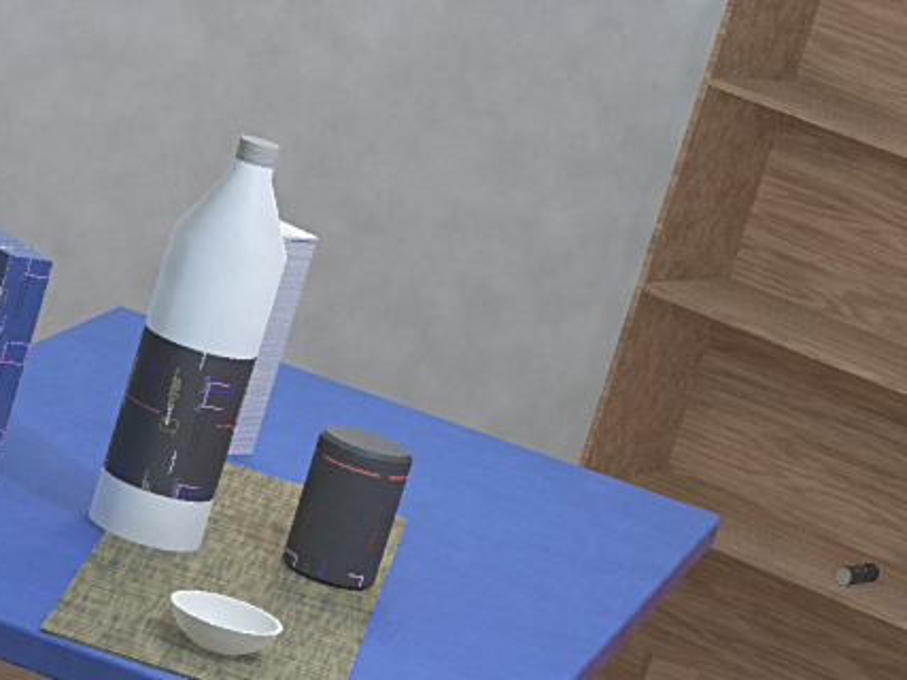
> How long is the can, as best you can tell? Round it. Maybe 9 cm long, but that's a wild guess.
12 cm
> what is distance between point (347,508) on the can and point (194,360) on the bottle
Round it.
17 cm
